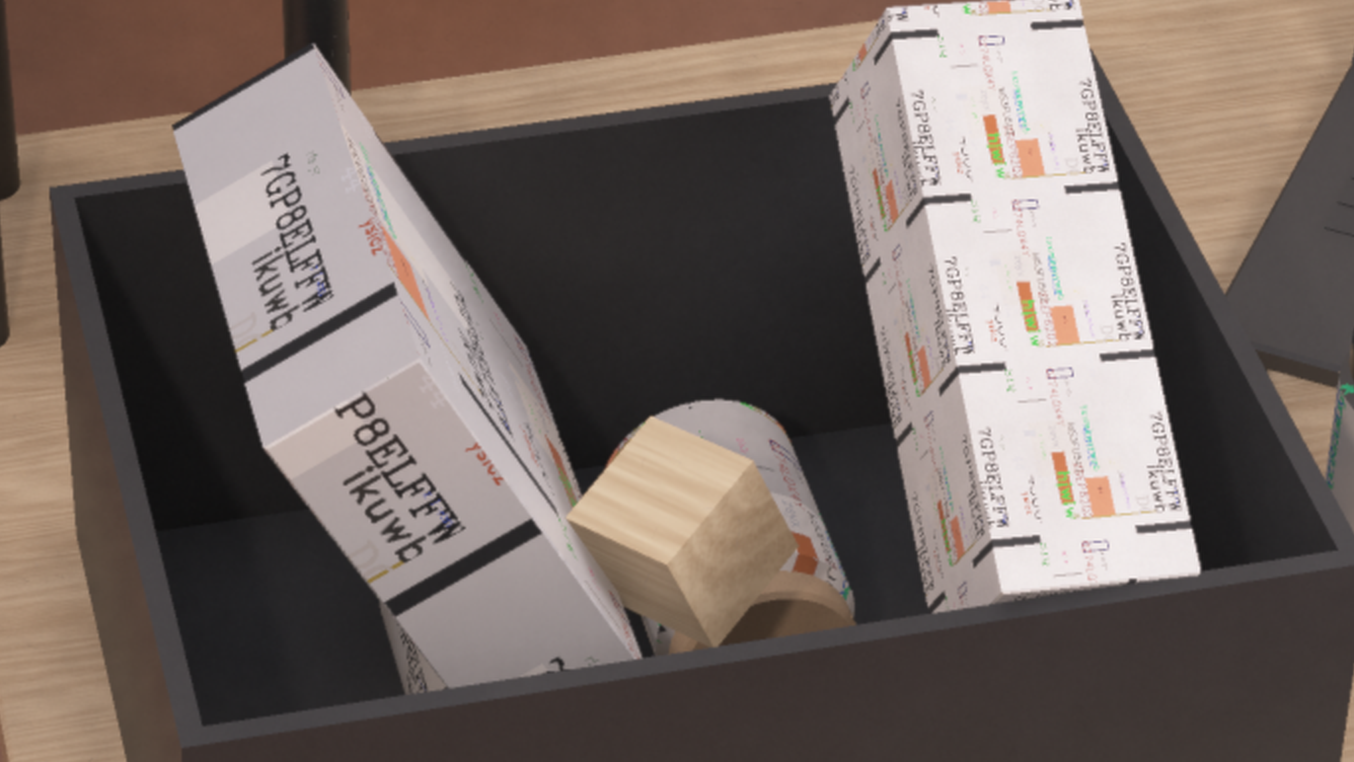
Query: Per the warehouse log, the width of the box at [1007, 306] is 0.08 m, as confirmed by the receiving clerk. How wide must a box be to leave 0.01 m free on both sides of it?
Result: 0.1 m
